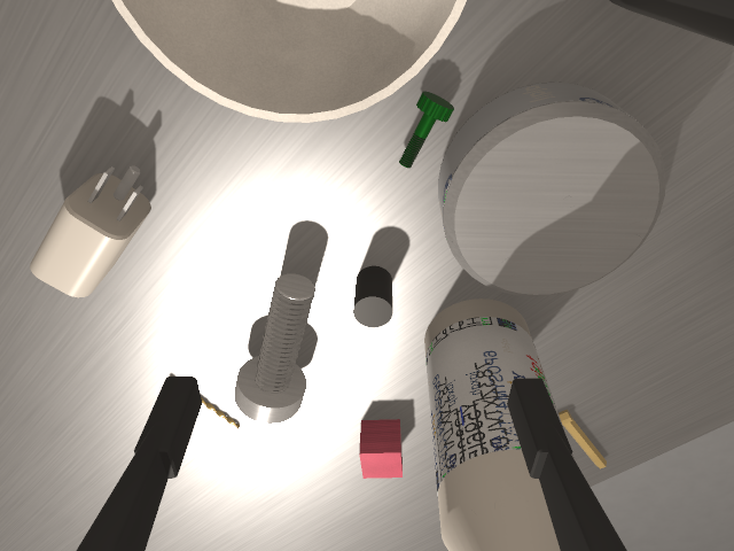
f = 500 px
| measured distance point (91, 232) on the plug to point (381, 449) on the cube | 197 millimetres |
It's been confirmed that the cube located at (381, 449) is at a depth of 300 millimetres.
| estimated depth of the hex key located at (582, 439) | 312 millimetres |
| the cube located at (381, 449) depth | 300 millimetres |
